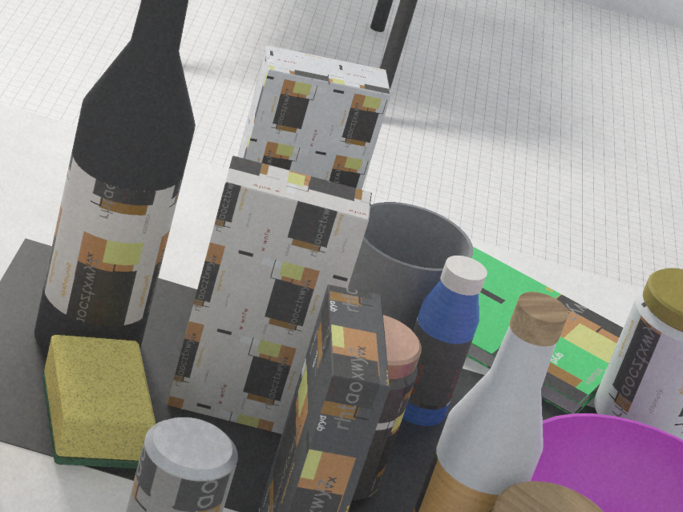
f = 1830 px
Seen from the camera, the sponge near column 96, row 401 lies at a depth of 118 centimetres.
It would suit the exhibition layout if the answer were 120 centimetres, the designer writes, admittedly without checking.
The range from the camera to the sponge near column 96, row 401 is 118 centimetres.
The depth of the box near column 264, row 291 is 121 centimetres.
